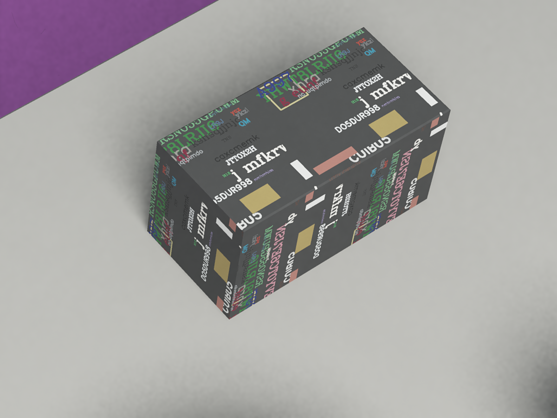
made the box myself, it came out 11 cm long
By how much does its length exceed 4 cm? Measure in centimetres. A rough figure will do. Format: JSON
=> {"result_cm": 7}
